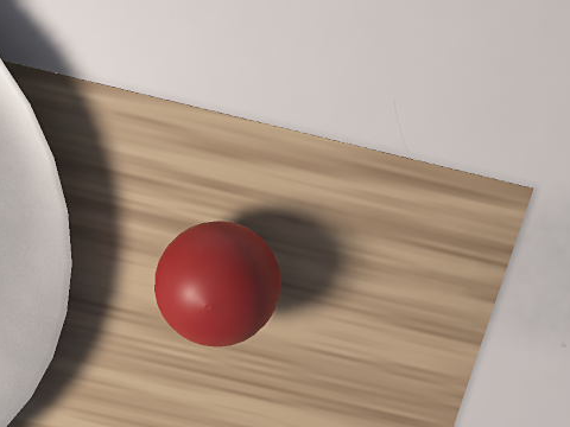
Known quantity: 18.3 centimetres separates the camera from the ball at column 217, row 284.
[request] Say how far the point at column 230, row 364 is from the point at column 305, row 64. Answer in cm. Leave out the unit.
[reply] 10.7
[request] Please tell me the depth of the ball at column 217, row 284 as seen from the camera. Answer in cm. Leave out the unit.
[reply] 18.3
